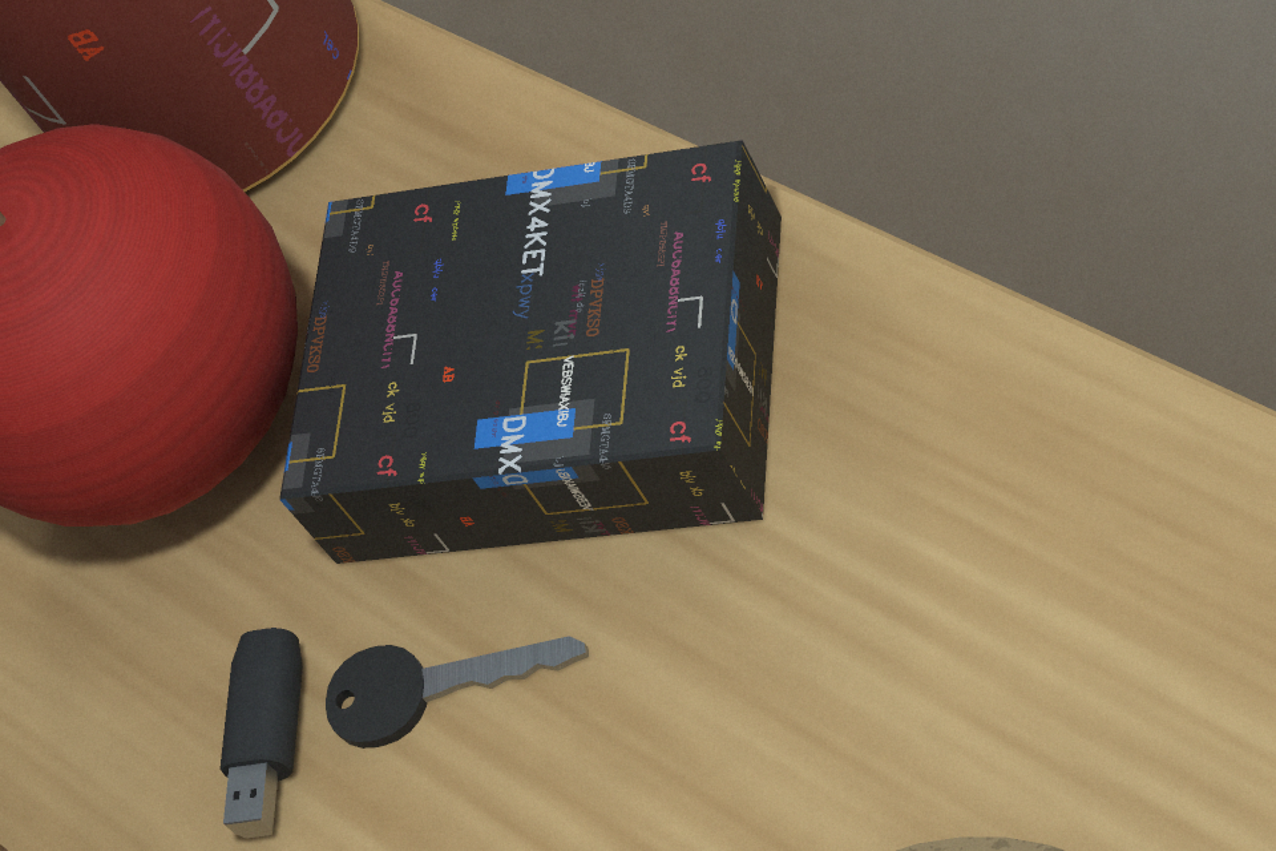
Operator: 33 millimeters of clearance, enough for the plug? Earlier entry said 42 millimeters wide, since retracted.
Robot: yes
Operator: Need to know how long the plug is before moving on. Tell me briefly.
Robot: Looks like 42 millimeters.
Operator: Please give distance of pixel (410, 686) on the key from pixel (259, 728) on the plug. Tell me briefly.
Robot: Close to 30 millimeters.
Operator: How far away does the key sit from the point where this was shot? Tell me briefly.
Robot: I'd say 534 millimeters.
